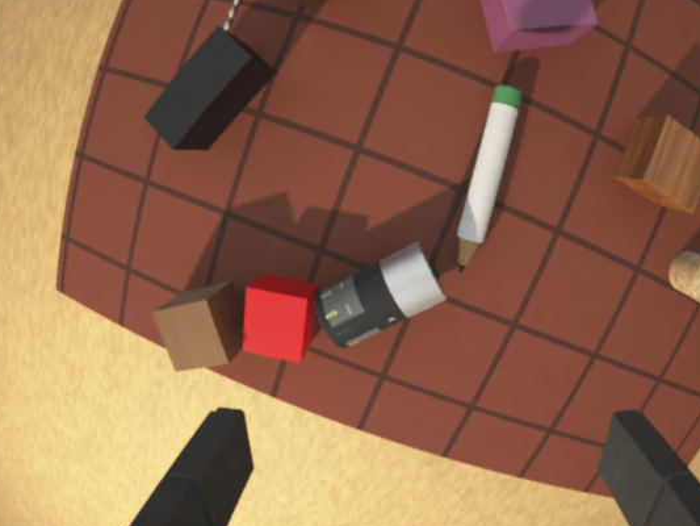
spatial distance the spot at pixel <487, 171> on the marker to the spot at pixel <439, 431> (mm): 163
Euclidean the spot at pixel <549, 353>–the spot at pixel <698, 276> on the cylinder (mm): 101
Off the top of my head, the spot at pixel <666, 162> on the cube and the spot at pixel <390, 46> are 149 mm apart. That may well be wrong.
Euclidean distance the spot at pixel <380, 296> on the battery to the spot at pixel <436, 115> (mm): 99
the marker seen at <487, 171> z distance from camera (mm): 206
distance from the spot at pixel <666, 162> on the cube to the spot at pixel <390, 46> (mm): 154
